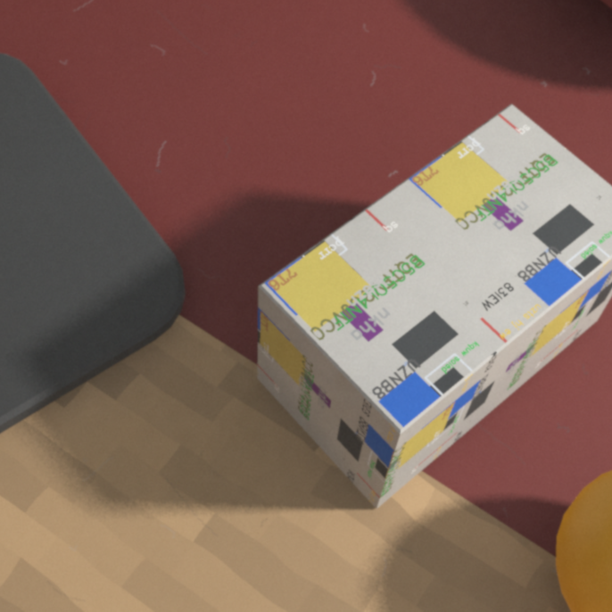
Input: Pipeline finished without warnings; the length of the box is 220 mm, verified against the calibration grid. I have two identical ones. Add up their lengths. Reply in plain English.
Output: Going by the figure you gave, it's 440 mm.
